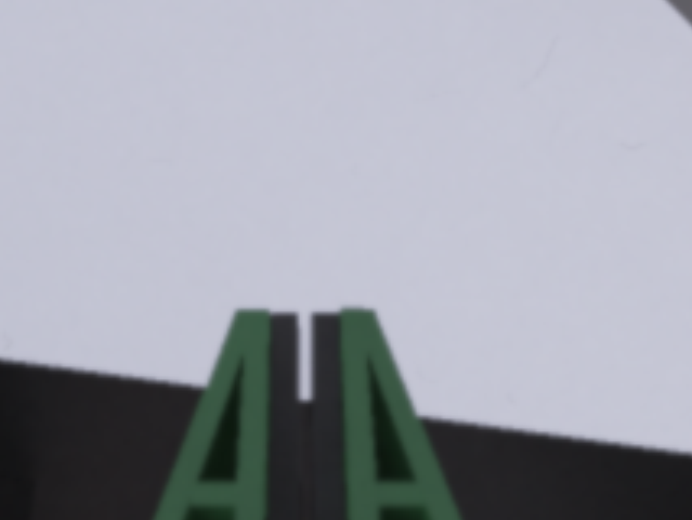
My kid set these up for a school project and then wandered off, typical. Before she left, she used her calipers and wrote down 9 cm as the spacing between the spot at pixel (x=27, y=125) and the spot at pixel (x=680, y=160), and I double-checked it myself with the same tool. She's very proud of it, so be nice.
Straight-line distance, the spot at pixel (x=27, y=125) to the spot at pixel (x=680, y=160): 9 cm.
